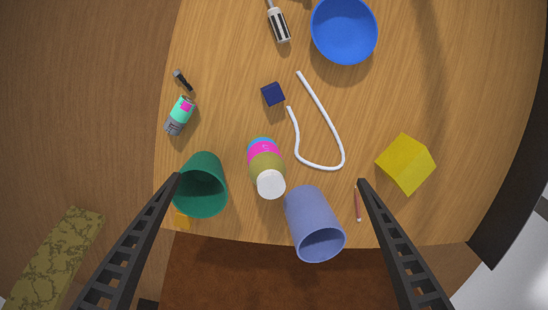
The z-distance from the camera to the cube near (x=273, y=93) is 290 millimetres.
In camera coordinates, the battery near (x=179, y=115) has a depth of 280 millimetres.
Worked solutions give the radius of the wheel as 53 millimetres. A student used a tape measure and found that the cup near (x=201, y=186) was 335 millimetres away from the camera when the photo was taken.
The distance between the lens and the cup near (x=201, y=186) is 335 millimetres.
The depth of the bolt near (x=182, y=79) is 278 millimetres.
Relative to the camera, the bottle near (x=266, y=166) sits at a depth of 254 millimetres.
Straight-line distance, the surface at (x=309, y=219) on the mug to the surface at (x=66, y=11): 1516 millimetres.
